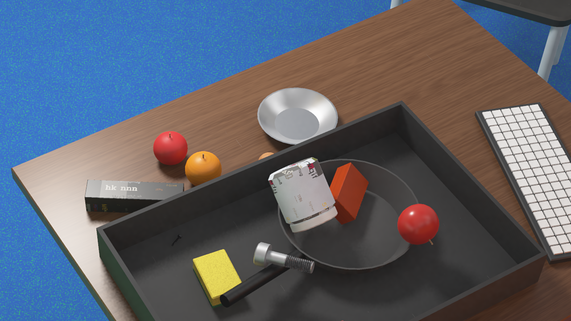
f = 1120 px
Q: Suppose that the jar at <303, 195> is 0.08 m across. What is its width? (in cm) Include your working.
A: Physical size = 8.0 cm (your figure)
So the width is 8.0 cm.
